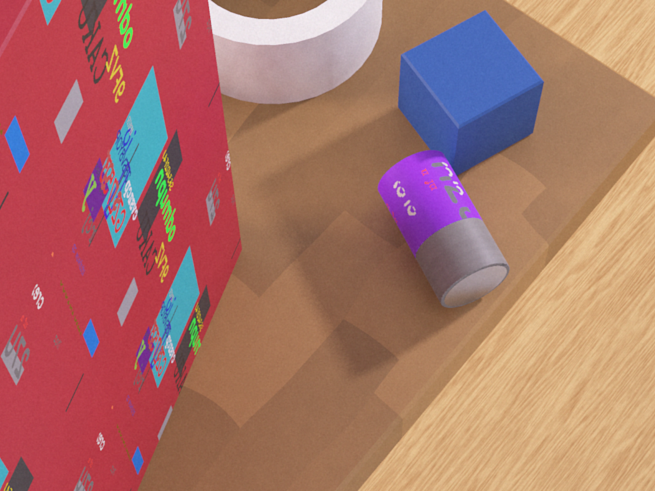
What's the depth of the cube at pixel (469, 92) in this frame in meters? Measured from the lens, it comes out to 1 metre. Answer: 1
